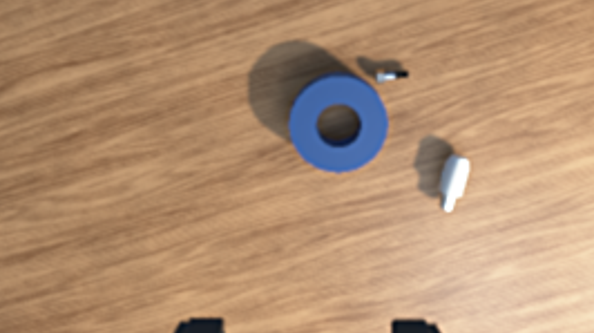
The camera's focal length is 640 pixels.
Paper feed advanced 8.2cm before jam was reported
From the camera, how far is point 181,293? 51.5cm
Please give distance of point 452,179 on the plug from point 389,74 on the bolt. 8.9cm
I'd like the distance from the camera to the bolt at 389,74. 44.8cm
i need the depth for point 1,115 47.2cm
